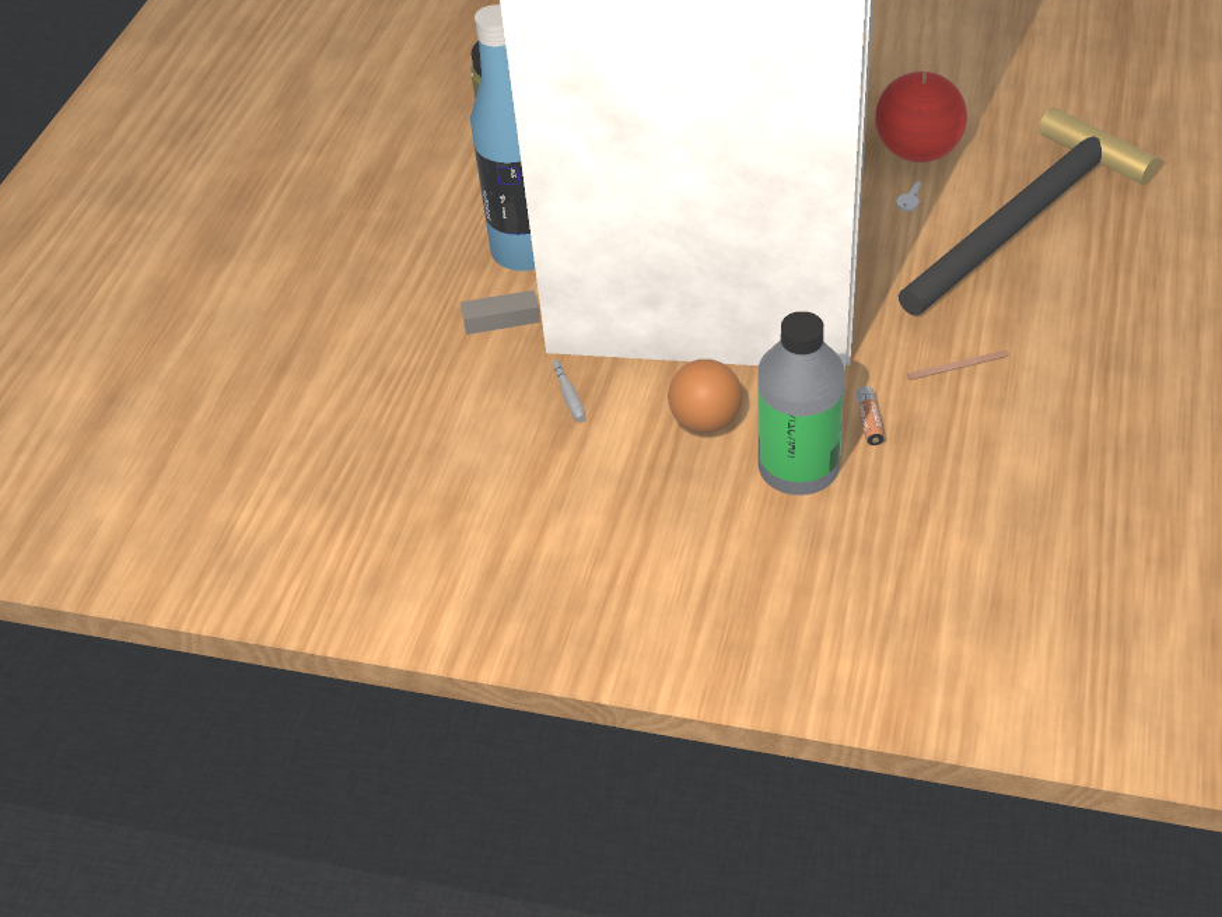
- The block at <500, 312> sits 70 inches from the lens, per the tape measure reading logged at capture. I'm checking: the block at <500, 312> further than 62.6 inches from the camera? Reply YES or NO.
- YES.
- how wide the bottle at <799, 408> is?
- 3.1 inches.
